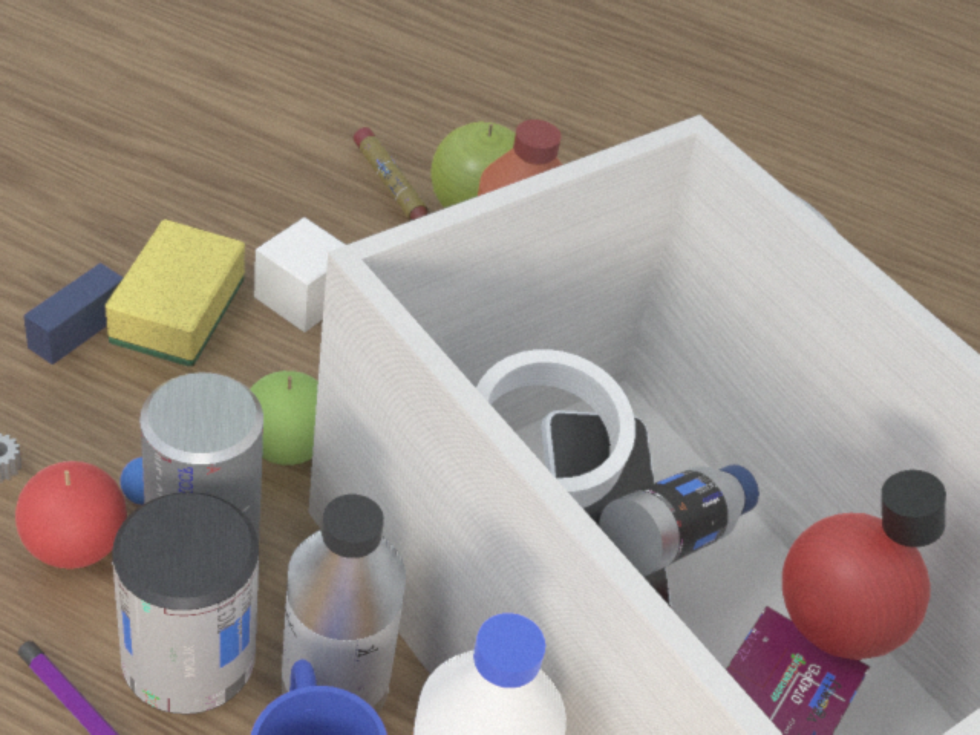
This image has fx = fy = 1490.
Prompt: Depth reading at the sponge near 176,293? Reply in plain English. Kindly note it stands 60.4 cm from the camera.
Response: The depth of the sponge near 176,293 is 60.4 cm.

